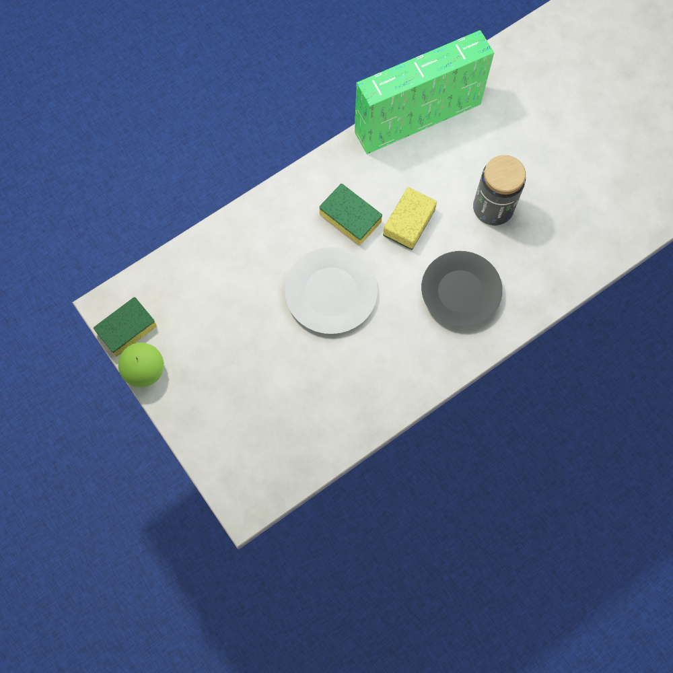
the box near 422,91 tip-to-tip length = 0.28 metres
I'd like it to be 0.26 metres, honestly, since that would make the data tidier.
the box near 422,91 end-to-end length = 0.28 metres
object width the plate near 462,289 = 0.15 metres
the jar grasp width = 0.08 metres
